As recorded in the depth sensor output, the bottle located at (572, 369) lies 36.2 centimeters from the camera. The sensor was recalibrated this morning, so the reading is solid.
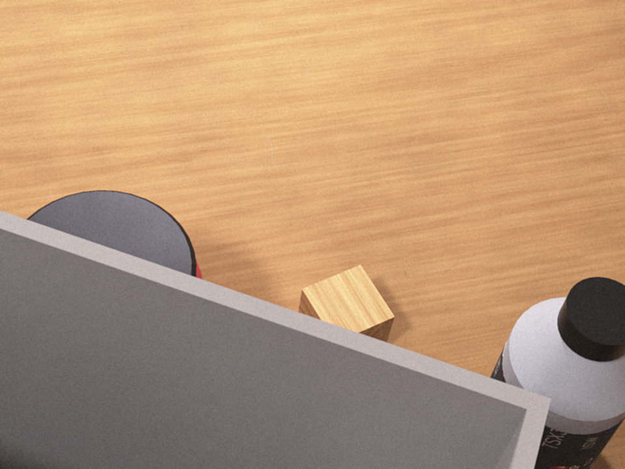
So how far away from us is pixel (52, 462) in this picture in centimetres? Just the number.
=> 36
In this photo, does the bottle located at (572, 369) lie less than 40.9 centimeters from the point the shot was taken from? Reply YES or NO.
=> YES
